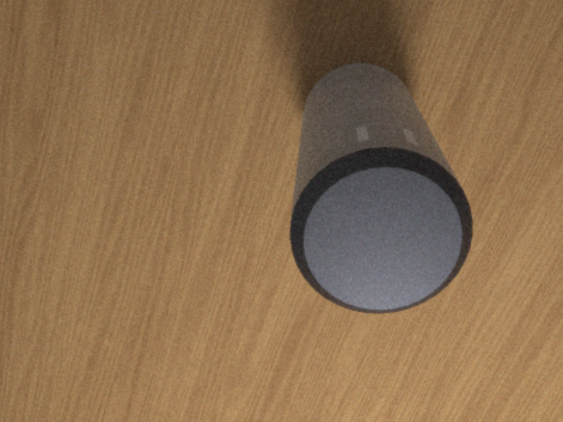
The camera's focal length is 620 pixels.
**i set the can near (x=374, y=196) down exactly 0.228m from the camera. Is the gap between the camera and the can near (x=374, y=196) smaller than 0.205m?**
No.

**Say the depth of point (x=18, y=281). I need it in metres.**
0.469m.

